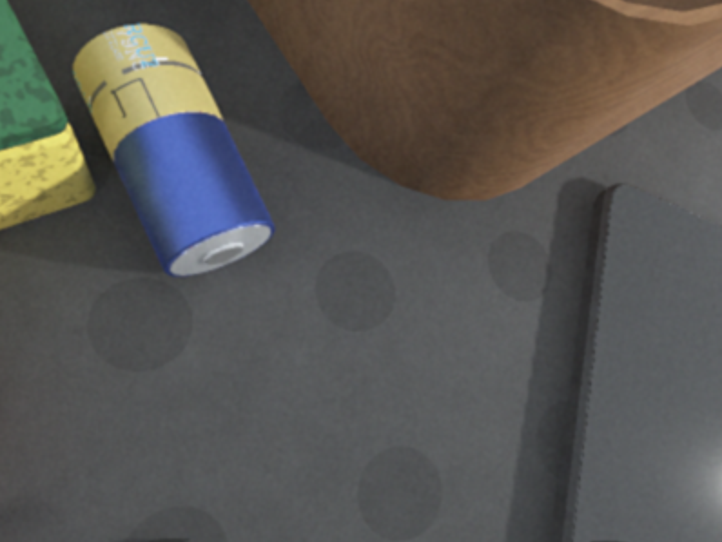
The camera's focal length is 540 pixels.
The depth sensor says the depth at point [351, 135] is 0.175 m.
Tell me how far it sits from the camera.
It's 0.175 m.

